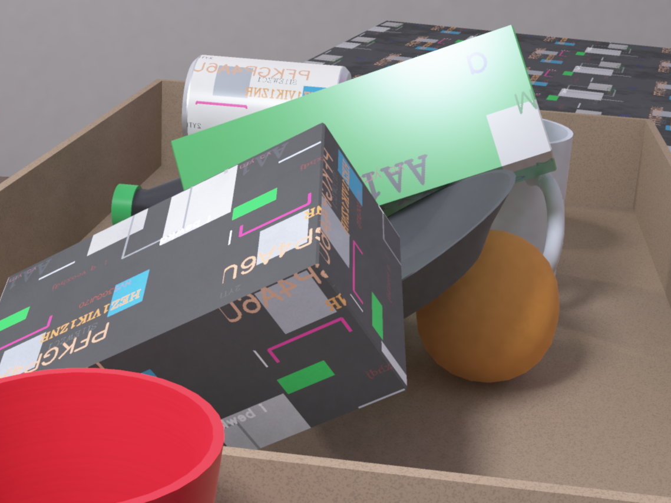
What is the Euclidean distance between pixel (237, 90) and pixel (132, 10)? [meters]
2.254m.

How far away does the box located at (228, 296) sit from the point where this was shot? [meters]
0.402m.

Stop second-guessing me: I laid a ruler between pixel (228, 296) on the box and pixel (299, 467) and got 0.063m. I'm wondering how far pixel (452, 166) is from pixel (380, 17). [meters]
2.443m.

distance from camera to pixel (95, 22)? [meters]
2.972m.

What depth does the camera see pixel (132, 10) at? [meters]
2.966m.

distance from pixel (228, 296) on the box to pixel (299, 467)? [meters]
0.063m.

